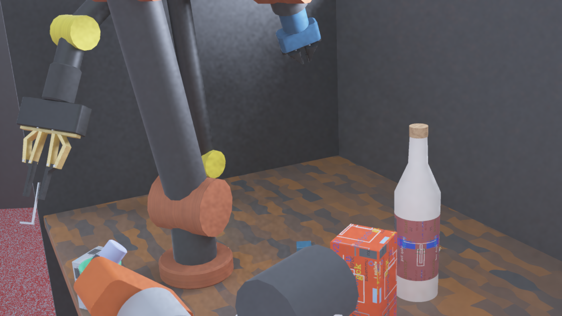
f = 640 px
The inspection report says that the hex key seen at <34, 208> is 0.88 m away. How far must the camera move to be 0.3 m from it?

0.58 m

